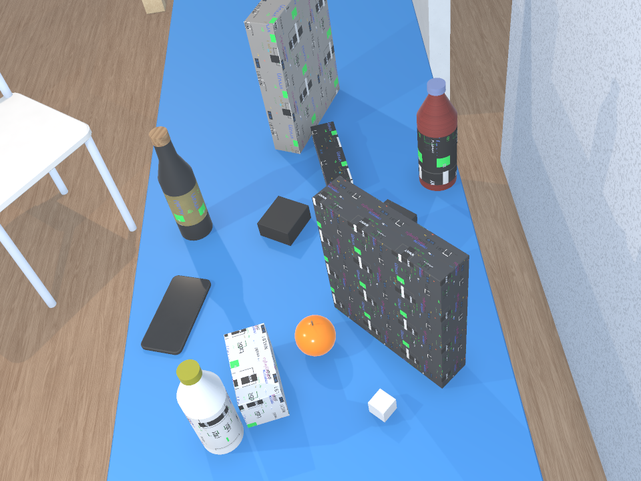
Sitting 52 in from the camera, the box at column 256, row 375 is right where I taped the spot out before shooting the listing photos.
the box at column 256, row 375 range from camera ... 52 in
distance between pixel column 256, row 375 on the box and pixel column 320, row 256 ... 15 in
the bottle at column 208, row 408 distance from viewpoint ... 47 in
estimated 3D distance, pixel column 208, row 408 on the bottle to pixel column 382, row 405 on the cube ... 13 in
